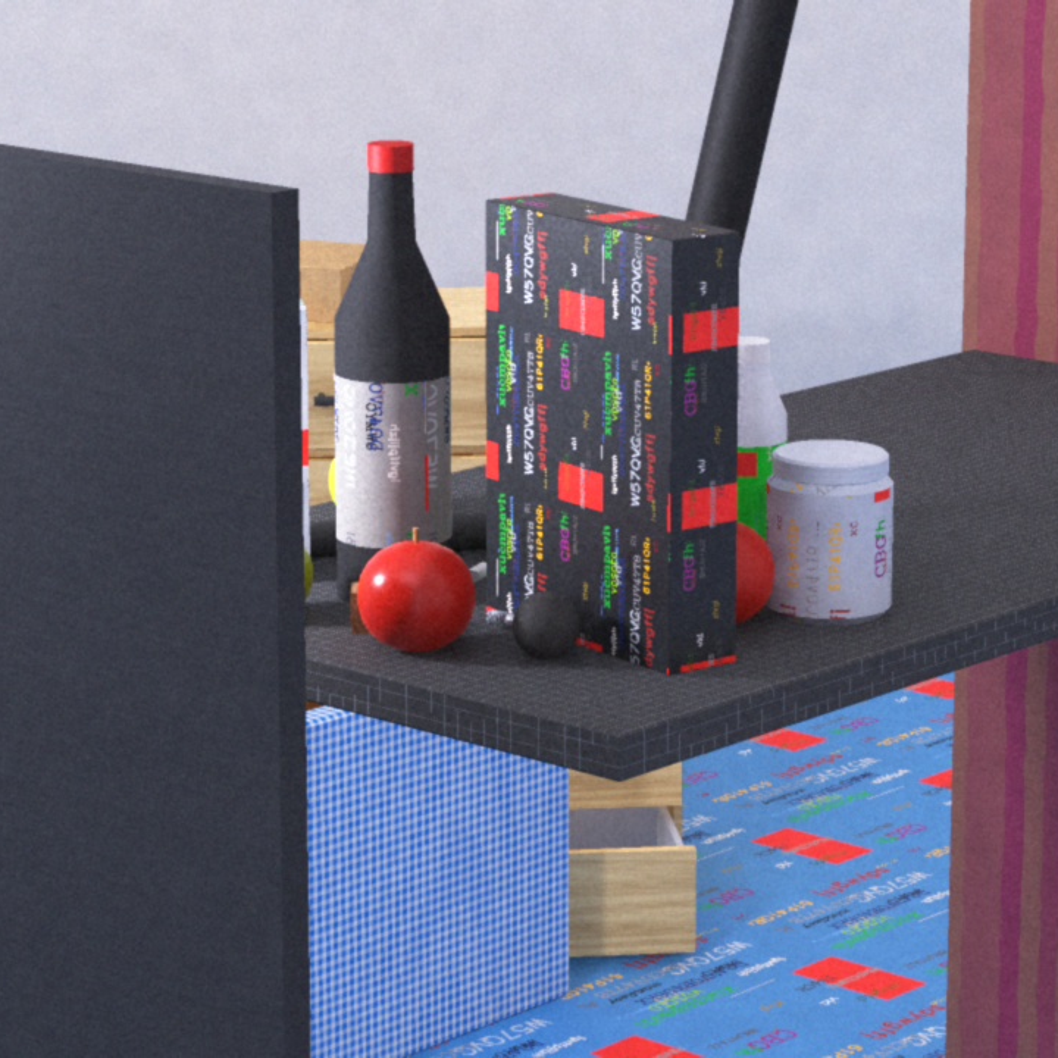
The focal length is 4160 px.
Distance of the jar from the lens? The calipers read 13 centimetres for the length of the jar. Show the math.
Actual size = 13.0 cm, as given
Edge pixels: (829, 440), (829, 625)
Size in pixels = 625 − 440 = 185 px
Distance = focal length × actual size ÷ size in pixels = 4160 × 13.0 ÷ 185 = 292.3 cm
